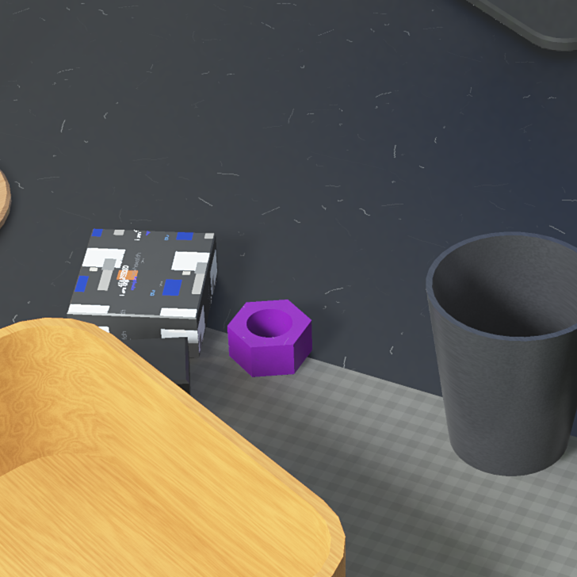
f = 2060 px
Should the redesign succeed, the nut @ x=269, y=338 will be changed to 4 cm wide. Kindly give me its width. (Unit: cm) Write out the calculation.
Distance from the camera ~ 108.5 cm
Endpoints: (228, 341), (312, 335)
Apparent size = sqrt((312 - 228)**2 + (341 - 335)**2) = 84 px
Real size = distance from the camera * apparent size / focal length = 108.5 * 84 / 2060 = 4.4 cm
